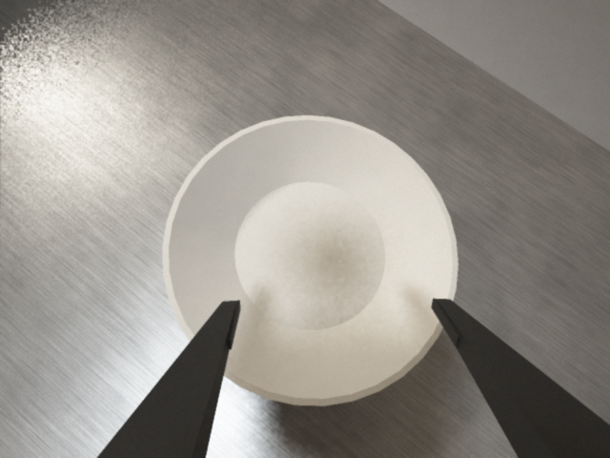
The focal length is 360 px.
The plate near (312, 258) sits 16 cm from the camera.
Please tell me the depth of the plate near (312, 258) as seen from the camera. The depth of the plate near (312, 258) is 16 cm.
